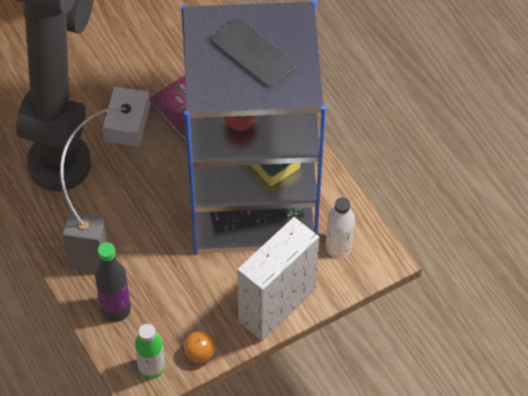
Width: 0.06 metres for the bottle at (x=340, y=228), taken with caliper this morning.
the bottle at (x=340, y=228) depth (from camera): 3.52 metres
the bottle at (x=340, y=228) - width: 0.06 metres
